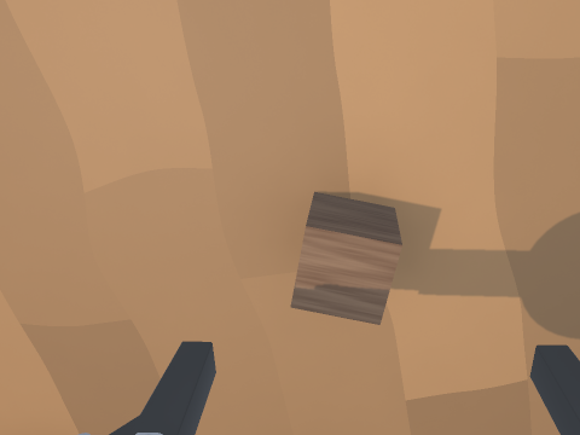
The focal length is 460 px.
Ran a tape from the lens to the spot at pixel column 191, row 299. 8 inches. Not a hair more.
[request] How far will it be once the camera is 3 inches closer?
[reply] 5 inches
